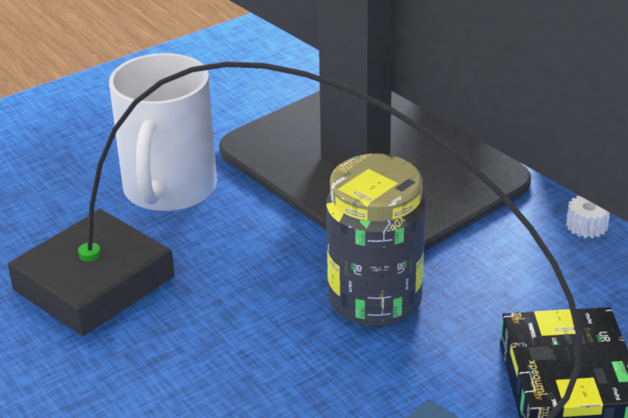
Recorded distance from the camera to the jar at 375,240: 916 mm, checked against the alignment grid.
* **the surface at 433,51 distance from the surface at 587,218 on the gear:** 188 mm
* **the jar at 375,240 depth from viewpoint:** 916 mm
